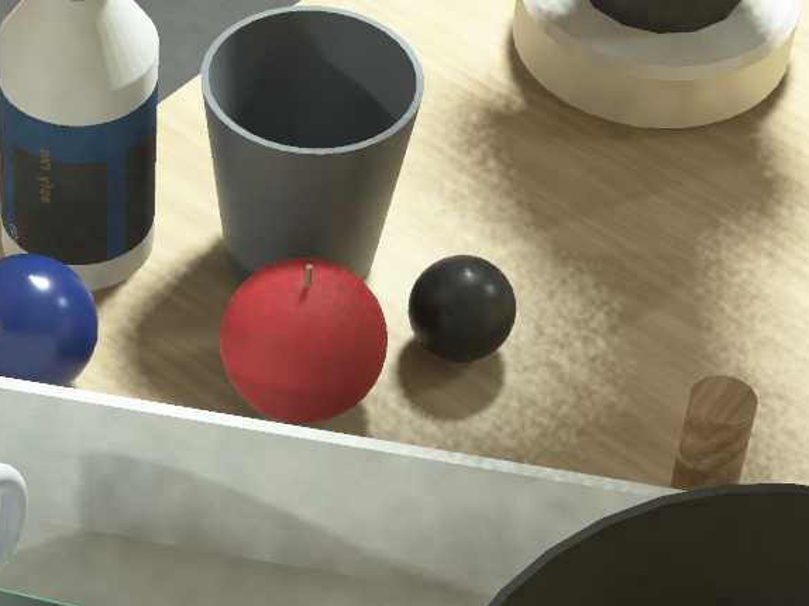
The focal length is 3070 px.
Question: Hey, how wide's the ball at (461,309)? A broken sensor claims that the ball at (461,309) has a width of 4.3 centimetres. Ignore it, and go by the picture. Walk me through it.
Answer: Distance ~ 120.4 cm
Edges: (408, 308), (515, 308)
Size in the image = 515 - 408 = 107 px
True size = distance * size in the image / focal length = 120.4 * 107 / 3070 = 4.2 cm
